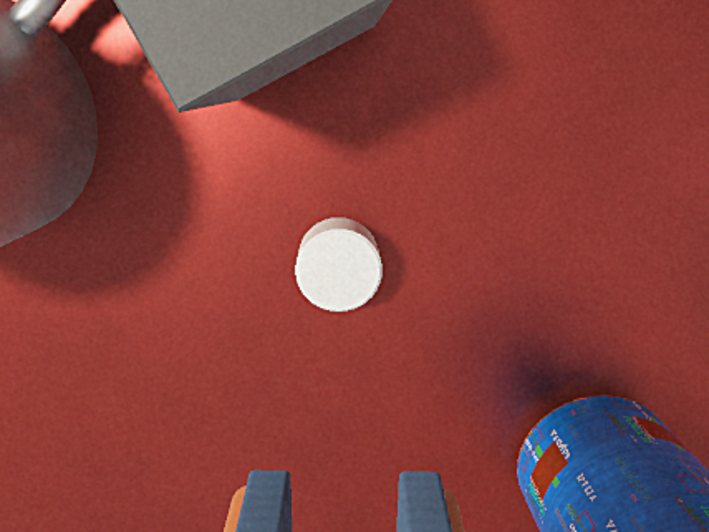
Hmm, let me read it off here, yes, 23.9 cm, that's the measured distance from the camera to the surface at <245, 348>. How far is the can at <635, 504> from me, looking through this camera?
That's 18.8 cm.

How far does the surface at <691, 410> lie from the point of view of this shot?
Depth: 25.4 cm.

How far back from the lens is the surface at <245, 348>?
That's given as 23.9 cm.

